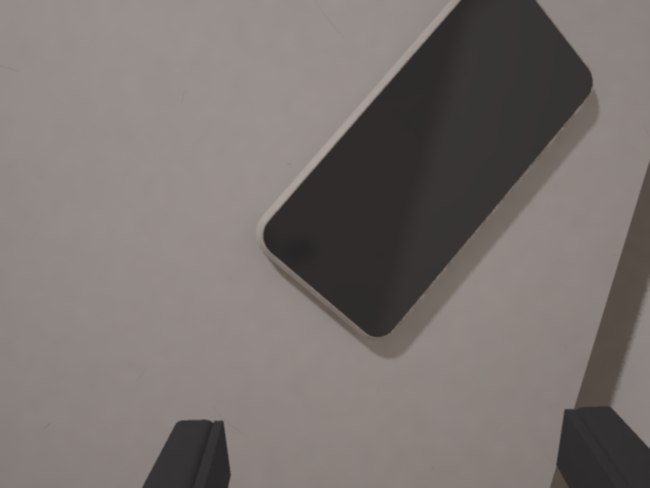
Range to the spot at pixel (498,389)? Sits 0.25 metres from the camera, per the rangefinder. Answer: 0.25 metres
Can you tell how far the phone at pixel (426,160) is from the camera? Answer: 0.215 metres
